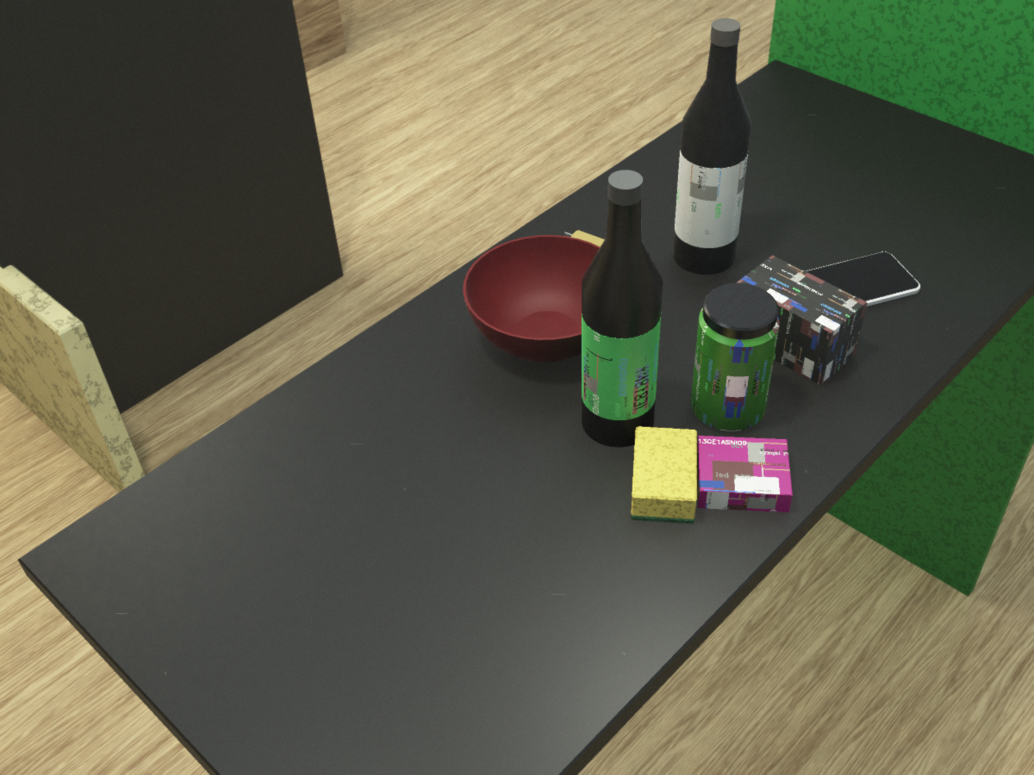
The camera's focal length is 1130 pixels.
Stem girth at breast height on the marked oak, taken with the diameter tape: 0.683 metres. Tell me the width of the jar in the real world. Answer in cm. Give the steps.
Depth: about 111.5 cm
Endpoints: (695, 351), (773, 362)
Apparent size = sqrt((773 - 695)^2 + (362 - 351)^2) = 79 px
Actual size = depth * apparent size / focal length = 111.5 * 79 / 1130 = 7.8 cm
